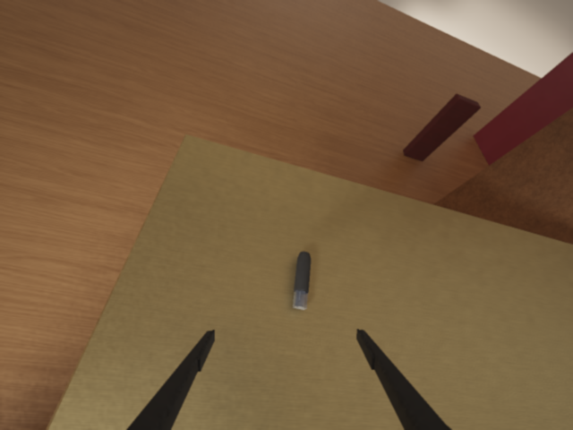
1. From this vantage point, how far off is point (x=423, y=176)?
The camera is 152.8cm from point (x=423, y=176).
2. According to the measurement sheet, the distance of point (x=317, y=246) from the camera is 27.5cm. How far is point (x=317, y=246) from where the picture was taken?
The camera is 27.5cm from point (x=317, y=246).
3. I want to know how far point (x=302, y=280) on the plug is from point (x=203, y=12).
It comes to 224.3cm.
